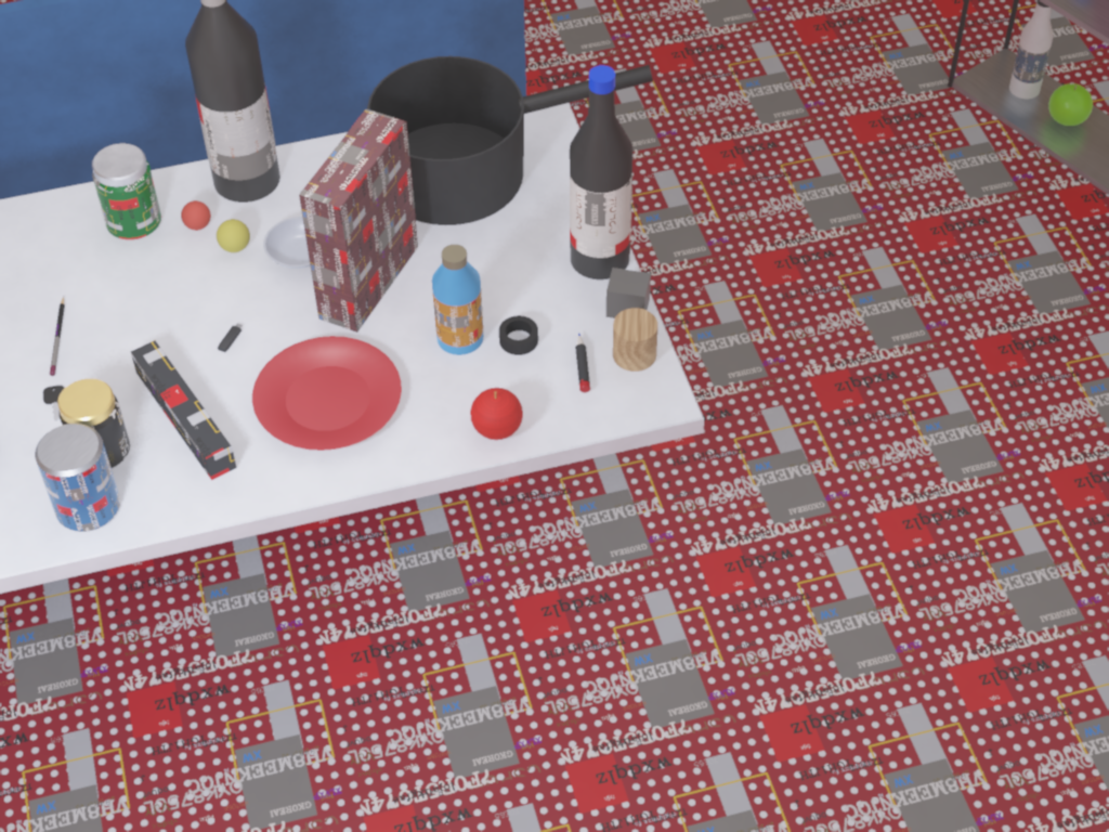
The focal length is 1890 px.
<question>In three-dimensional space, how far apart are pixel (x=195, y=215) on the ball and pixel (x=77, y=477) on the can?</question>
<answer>0.48 m</answer>
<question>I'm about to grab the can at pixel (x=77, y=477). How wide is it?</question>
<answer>0.07 m</answer>
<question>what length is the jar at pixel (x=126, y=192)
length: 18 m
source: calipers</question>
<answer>I think there's been a mix-up: it looks like 0.12 m, not 18 m.</answer>
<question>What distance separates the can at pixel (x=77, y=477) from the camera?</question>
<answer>2.06 m</answer>
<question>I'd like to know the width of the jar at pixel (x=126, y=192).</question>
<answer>0.07 m</answer>
